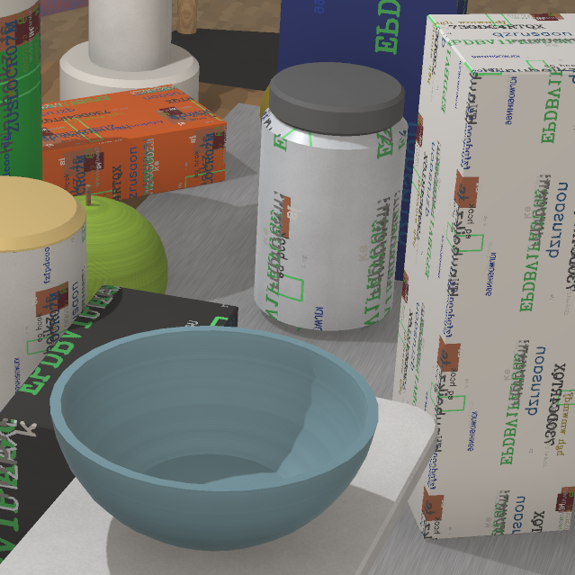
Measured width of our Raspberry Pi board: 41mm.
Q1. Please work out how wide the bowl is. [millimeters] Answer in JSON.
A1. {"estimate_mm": 85}

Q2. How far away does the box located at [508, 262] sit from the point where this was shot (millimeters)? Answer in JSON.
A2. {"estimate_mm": 731}

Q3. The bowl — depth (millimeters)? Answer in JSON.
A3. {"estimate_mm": 553}

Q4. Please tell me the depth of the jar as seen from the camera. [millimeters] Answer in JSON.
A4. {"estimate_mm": 906}

